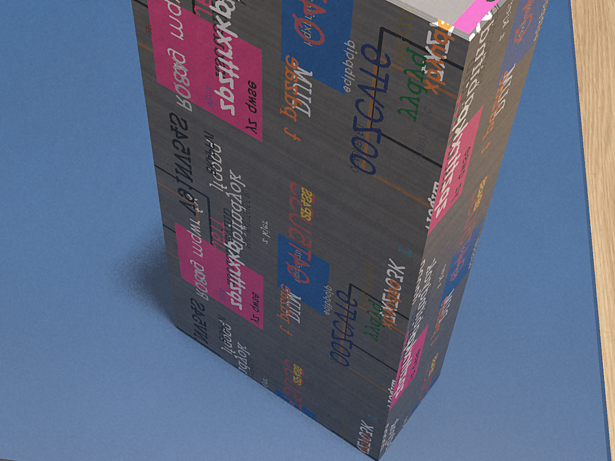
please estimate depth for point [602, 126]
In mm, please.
1392

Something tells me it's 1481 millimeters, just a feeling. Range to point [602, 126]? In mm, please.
1392

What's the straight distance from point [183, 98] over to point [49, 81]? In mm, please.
197

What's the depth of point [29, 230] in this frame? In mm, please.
395

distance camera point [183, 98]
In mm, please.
262

